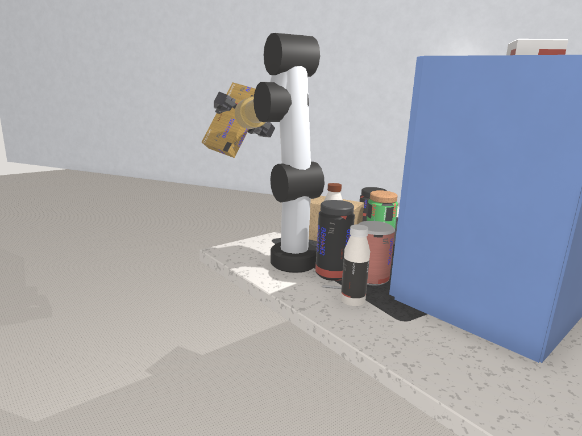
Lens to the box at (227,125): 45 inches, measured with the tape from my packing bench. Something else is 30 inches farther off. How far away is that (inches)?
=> 75 inches
